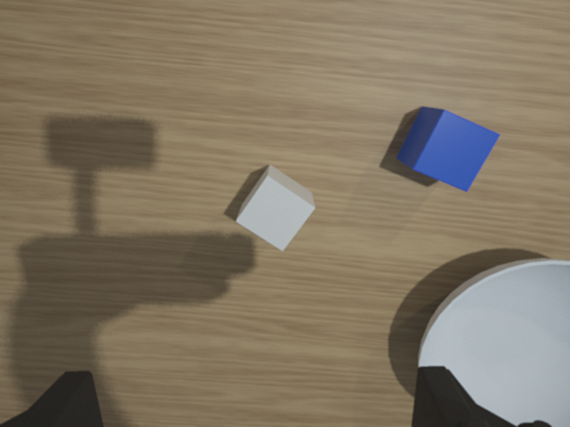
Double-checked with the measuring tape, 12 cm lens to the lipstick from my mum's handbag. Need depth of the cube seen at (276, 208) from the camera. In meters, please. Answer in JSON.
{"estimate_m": 0.281}
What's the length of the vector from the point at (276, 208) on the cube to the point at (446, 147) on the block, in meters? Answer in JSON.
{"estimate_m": 0.126}
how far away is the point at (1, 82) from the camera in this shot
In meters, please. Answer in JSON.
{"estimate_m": 0.294}
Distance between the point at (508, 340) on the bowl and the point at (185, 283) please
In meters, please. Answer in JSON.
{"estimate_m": 0.308}
